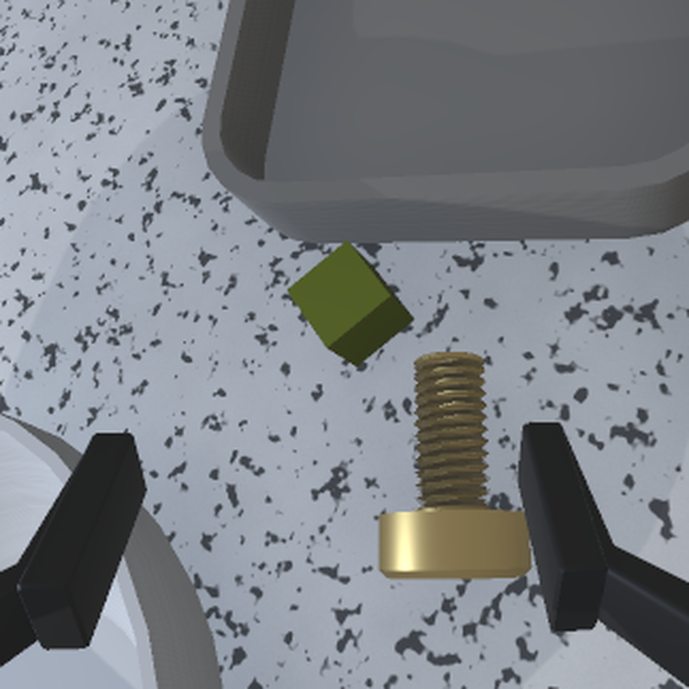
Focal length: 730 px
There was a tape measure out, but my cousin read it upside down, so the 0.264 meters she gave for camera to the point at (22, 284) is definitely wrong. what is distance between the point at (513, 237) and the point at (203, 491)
0.126 meters

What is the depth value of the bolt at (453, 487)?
Maybe 0.184 meters.

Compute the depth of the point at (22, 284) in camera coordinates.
Maybe 0.294 meters.

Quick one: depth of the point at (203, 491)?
Roughly 0.239 meters.

